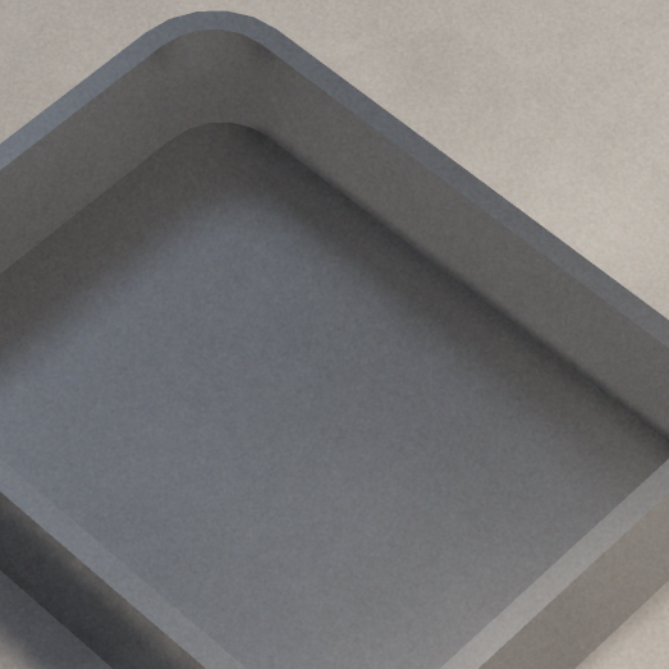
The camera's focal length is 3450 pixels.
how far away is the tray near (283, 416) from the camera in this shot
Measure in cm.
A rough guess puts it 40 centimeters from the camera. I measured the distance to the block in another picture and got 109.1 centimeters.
55.2cm
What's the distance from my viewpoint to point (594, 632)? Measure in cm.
52.4cm
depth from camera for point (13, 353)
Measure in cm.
56.1cm
